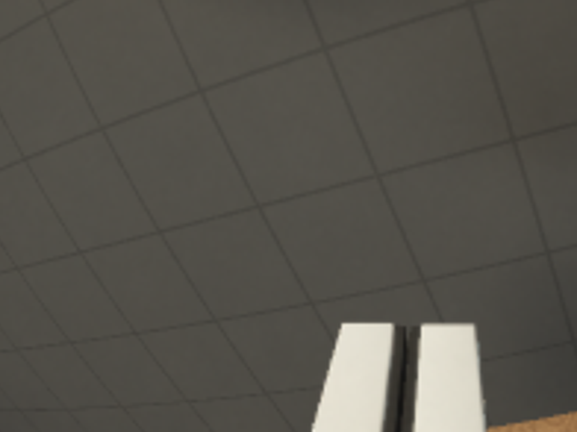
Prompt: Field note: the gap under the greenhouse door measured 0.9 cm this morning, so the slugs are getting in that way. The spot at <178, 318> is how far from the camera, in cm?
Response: 23.2 cm

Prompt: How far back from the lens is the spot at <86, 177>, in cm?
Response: 20.7 cm

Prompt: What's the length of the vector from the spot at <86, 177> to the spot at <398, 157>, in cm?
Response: 10.4 cm

